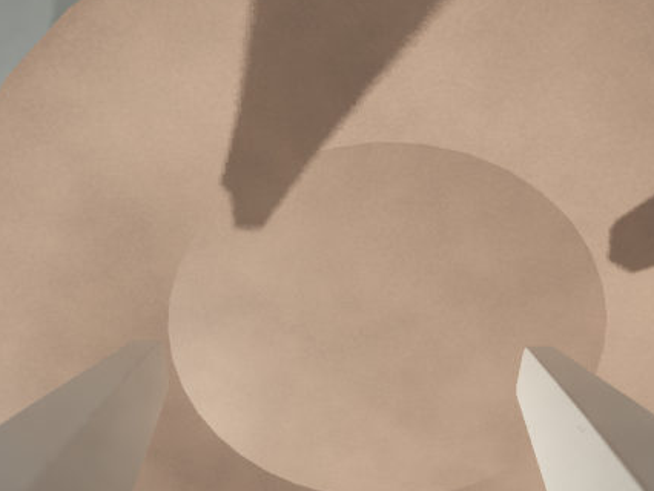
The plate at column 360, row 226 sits 5.1 inches from the camera.
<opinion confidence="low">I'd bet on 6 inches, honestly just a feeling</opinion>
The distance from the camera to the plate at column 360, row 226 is 5.1 inches.
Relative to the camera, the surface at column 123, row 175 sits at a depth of 4.7 inches.
